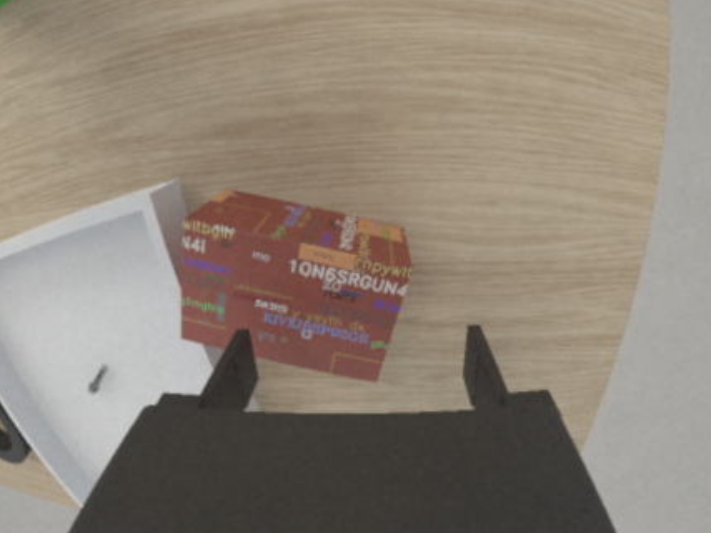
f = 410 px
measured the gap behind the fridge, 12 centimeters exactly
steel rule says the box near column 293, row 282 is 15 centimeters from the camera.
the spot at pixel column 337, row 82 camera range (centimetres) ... 17
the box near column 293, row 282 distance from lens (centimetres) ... 15
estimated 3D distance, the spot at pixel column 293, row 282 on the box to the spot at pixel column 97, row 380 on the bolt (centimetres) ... 18
